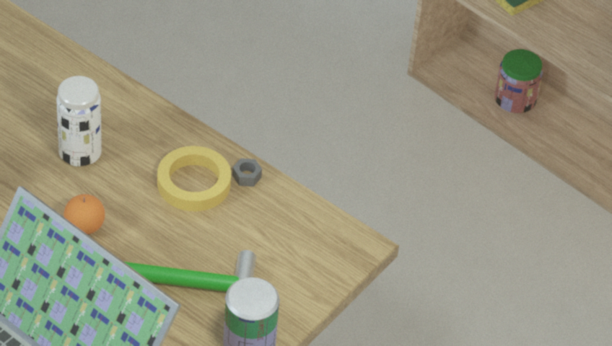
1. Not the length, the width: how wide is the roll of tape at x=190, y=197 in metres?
About 0.11 m.
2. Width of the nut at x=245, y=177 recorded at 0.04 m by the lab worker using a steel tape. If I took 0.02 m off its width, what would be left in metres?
0.02 m.
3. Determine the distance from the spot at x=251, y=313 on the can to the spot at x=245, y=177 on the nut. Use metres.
About 0.31 m.
